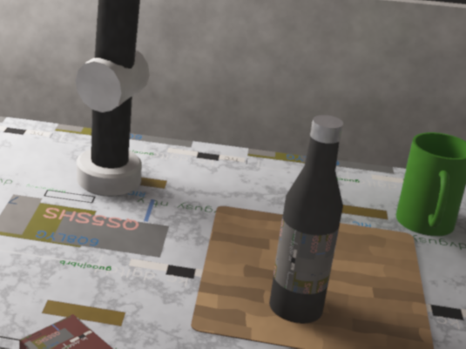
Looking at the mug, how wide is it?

0.074 m

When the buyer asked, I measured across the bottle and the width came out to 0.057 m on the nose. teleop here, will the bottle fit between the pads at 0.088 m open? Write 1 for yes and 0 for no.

1

